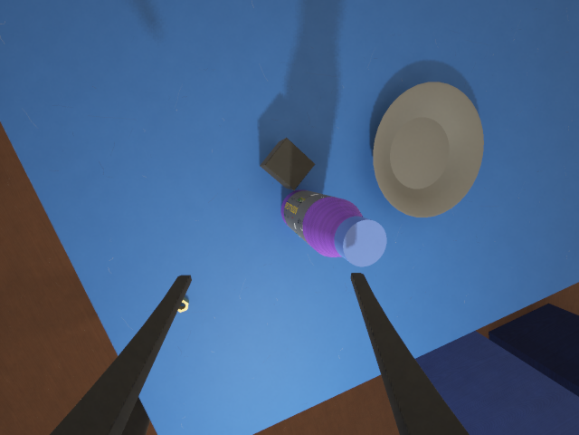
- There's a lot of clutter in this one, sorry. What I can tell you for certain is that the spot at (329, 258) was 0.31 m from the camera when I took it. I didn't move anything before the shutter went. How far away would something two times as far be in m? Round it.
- 0.62 m
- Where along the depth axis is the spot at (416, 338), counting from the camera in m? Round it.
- 0.37 m
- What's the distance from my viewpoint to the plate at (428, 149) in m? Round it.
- 0.31 m
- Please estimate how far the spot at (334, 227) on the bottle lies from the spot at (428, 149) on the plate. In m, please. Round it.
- 0.22 m
